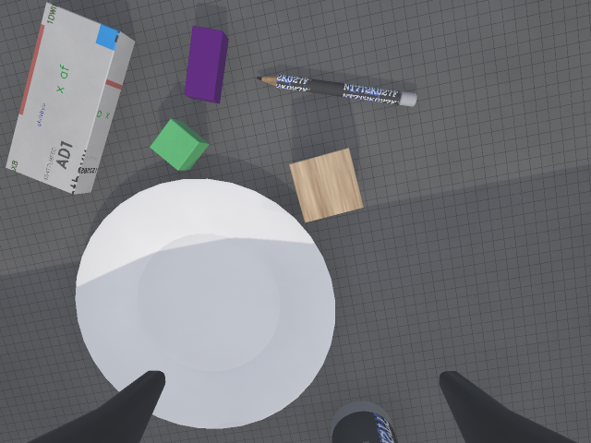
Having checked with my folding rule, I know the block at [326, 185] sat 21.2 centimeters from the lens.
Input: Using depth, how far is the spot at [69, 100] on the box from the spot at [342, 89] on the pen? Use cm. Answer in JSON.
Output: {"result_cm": 17.3}
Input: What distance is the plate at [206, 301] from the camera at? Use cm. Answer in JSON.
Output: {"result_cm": 26.3}
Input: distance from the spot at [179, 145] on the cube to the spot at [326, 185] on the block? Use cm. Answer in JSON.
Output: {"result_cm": 9.6}
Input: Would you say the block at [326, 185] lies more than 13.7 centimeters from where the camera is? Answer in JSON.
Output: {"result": true}
